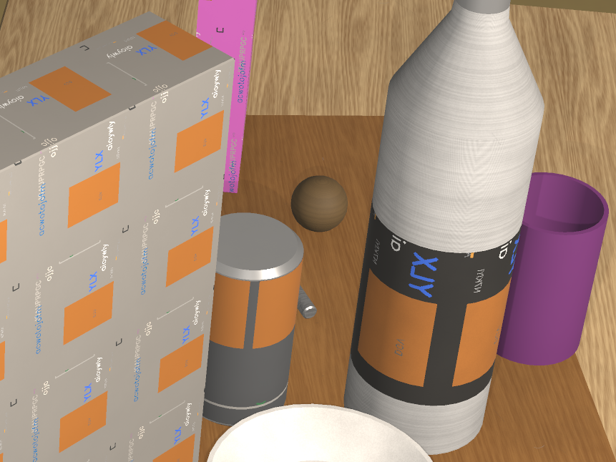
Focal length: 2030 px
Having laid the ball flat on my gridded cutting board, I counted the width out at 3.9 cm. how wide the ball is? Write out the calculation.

Actual size = 3.9 cm (given)
Answer: 3.9 cm
